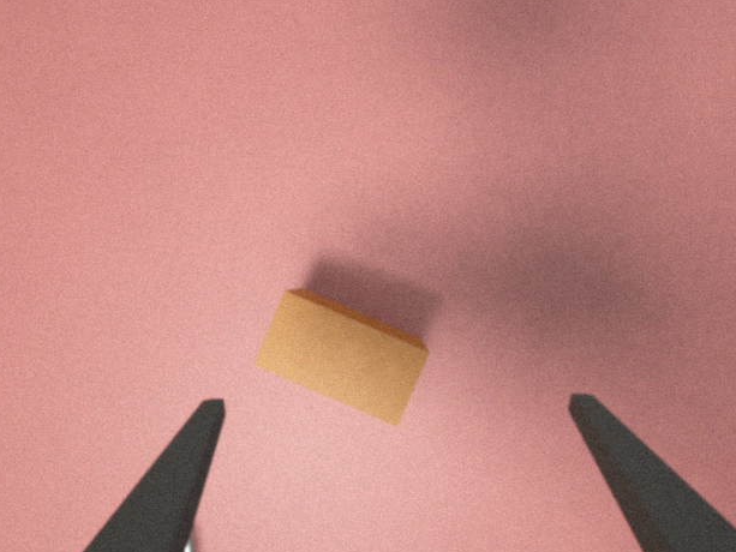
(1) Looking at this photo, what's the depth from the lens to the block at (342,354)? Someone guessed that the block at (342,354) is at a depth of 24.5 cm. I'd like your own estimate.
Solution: 18.6 cm or so.
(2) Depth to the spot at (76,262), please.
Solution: The depth is 22.9 cm.
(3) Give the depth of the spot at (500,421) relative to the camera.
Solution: Its depth is about 22.3 cm.
